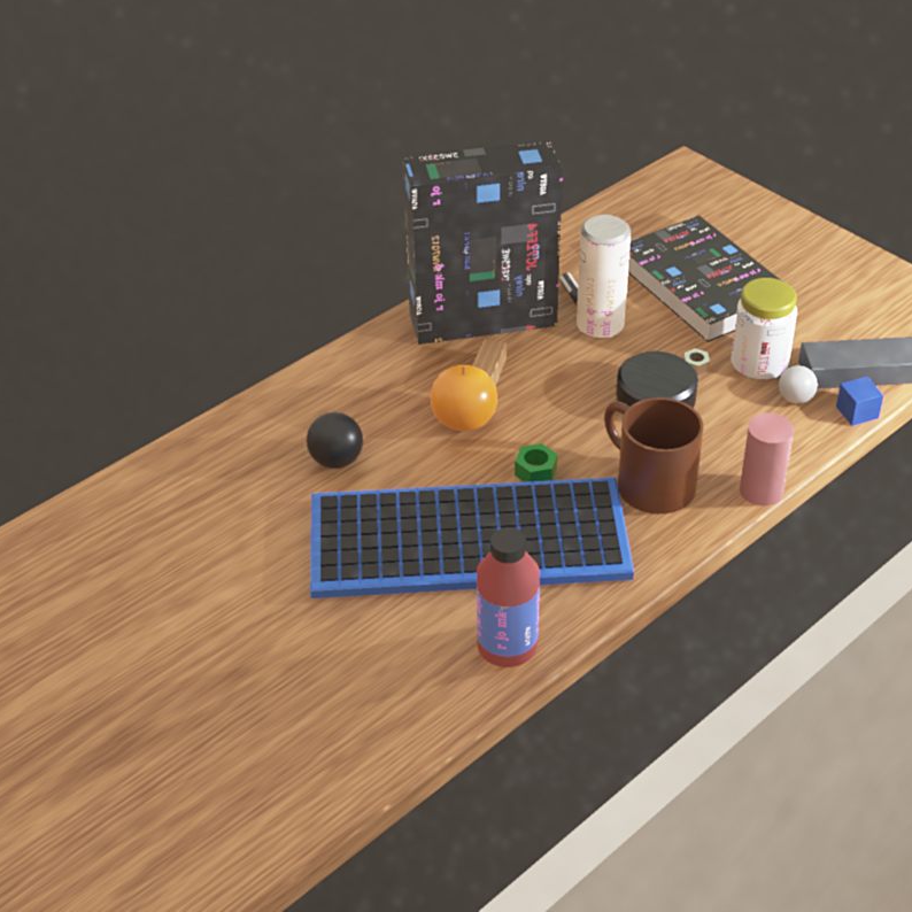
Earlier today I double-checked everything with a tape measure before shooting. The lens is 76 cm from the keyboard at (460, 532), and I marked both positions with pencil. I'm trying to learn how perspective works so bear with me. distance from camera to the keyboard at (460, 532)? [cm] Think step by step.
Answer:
Distance from the camera ~ 76.0 cm (your figure)
So the depth is 76.0 cm.
